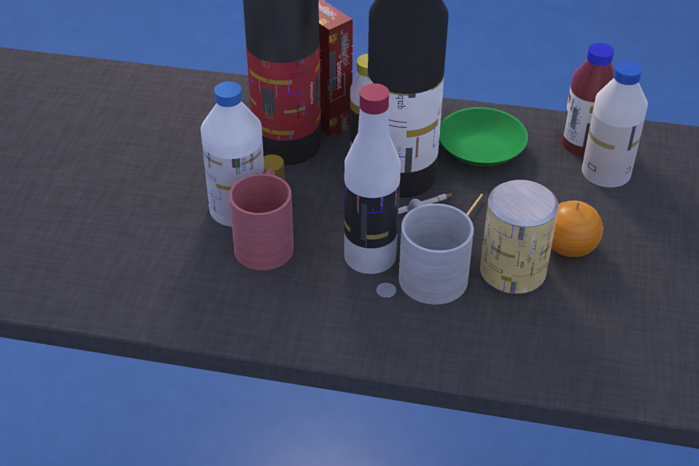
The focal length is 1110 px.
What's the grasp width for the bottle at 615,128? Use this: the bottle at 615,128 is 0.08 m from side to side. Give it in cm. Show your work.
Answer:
True size: about 8.0 cm (given)
No estimate is needed, so the answer is 8.0 cm.
